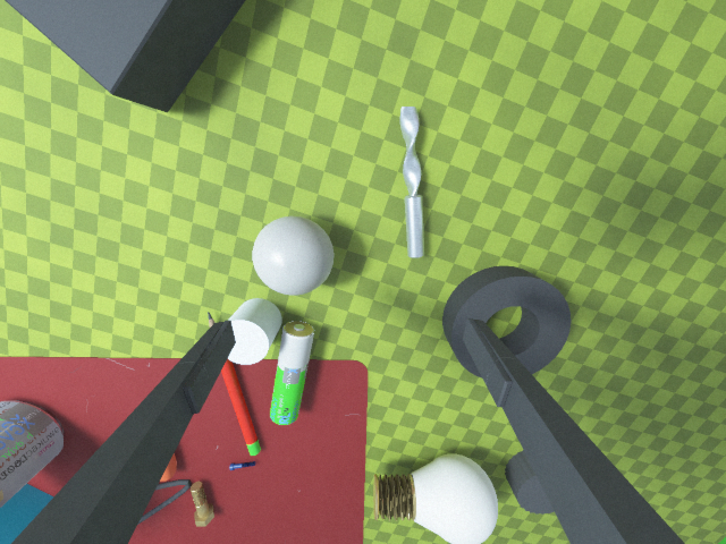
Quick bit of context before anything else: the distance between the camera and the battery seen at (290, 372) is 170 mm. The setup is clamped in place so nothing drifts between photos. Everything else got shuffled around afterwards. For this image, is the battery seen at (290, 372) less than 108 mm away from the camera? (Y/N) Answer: N
